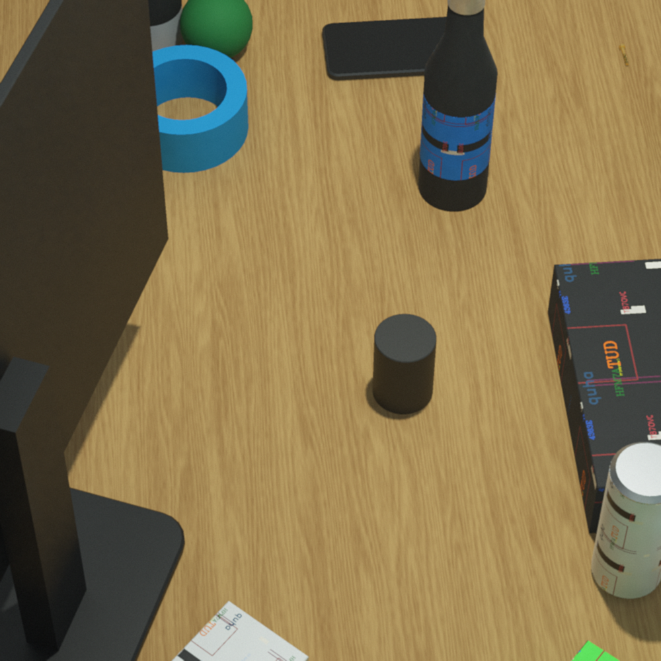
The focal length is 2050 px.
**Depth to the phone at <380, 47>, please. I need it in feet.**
6.2 ft

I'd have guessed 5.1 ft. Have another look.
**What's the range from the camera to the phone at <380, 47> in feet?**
6.2 ft

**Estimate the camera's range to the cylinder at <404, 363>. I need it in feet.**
5.2 ft

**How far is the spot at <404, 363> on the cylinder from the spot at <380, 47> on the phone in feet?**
1.4 ft

